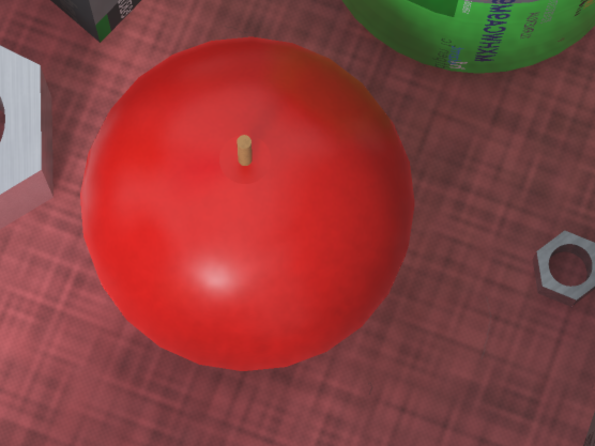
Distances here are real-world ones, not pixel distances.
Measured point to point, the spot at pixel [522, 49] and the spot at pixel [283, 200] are 77mm apart.
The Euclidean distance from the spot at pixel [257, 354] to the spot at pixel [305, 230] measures 28mm.
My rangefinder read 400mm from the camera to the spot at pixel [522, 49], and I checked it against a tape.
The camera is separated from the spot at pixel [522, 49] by 400mm.
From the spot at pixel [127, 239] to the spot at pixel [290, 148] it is 37mm.
